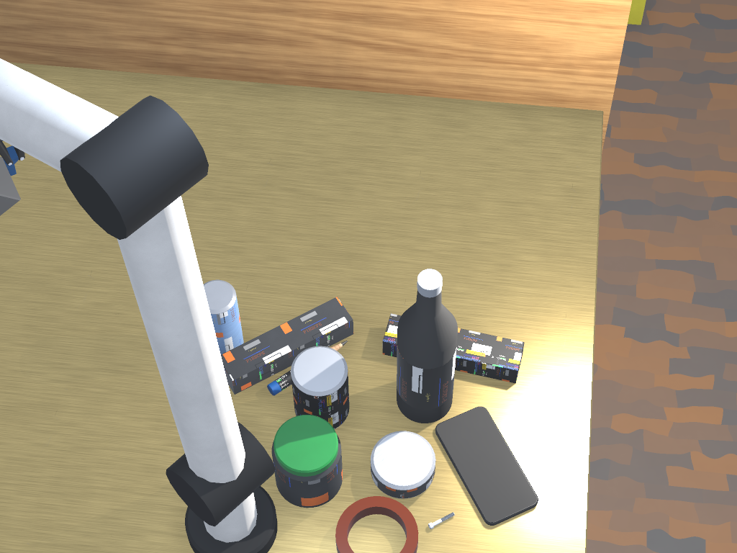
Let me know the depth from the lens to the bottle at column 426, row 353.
Relative to the camera, the bottle at column 426, row 353 sits at a depth of 6.2 feet.

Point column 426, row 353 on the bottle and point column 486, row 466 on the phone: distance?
The straight-line distance between point column 426, row 353 on the bottle and point column 486, row 466 on the phone is 0.7 feet.

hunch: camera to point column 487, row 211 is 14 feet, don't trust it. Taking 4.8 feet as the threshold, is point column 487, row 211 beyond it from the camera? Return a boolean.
True

